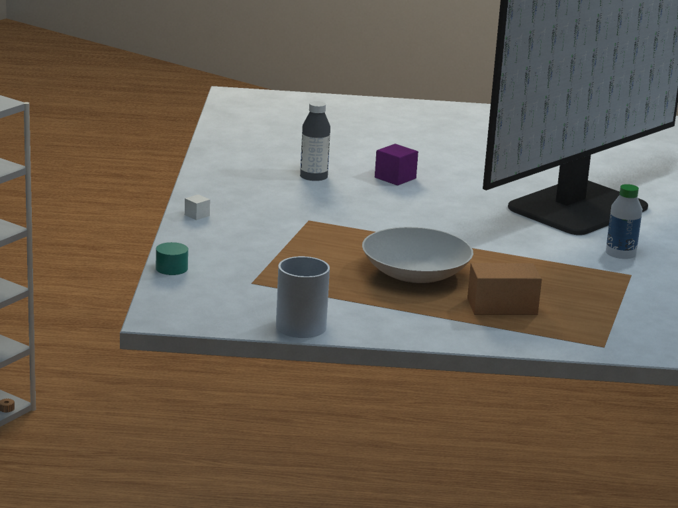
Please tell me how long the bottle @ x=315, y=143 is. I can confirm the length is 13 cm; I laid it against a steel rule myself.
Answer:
The longest visible dimension of the bottle @ x=315, y=143 is 13 cm.
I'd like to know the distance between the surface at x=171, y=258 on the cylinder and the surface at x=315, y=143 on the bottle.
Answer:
Straight-line distance, the surface at x=171, y=258 on the cylinder to the surface at x=315, y=143 on the bottle: 45 cm.
